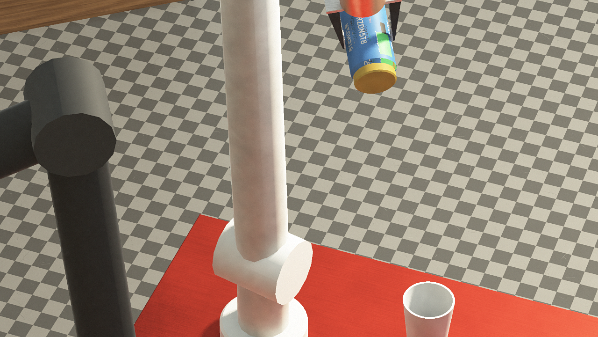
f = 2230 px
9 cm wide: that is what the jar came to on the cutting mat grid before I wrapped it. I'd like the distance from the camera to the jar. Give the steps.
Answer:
Physical size = 9.0 cm (your figure)
Edges: (347, 54), (392, 46)
Size in the image = sqrt((392 - 347)**2 + (54 - 46)**2) = 46 px
Distance from the camera = focal length * physical size / size in the image = 2230 * 9.0 / 46 = 436.3 cm
